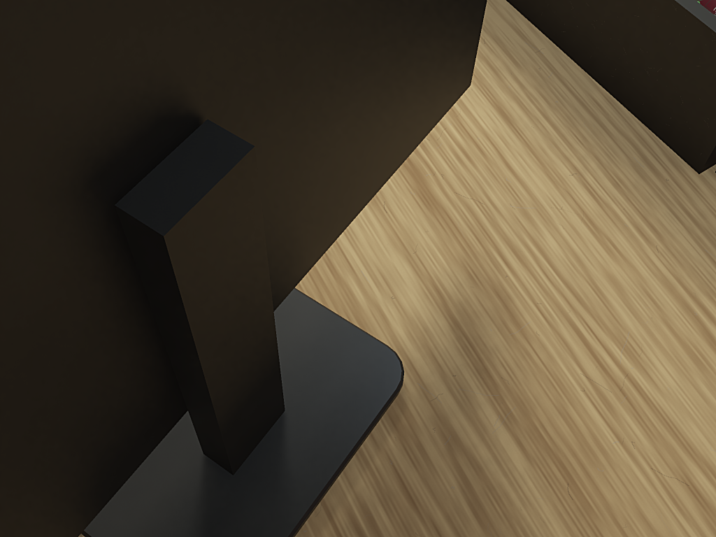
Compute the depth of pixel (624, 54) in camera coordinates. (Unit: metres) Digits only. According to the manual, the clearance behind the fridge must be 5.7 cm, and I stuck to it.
0.715
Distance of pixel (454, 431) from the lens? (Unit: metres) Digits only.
0.576
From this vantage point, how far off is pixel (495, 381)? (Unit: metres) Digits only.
0.597
